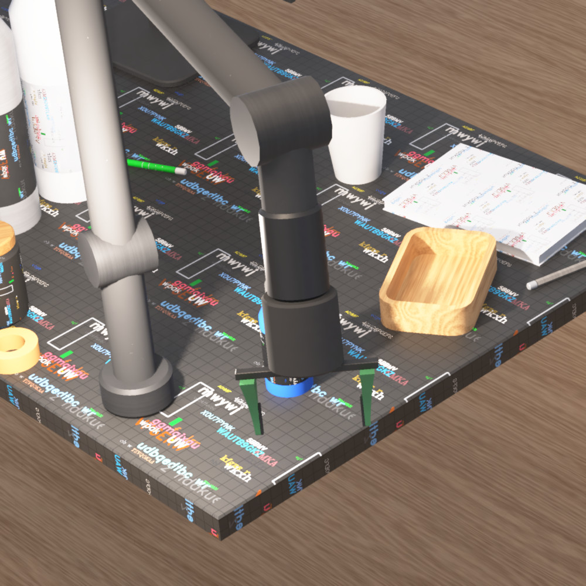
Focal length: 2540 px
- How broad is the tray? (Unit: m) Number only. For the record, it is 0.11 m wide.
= 0.11
